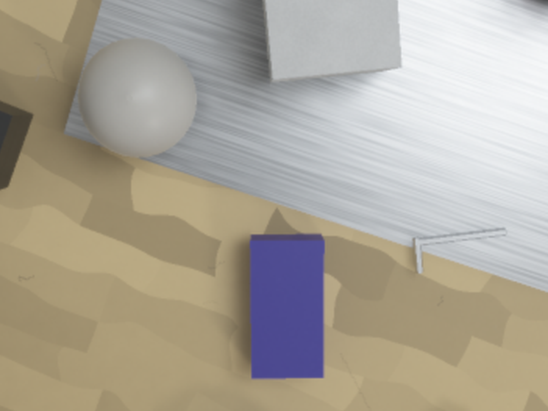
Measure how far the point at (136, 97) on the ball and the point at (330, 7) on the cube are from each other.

72 mm

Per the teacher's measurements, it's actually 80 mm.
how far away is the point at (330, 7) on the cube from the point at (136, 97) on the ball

80 mm

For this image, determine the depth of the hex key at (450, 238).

392 mm

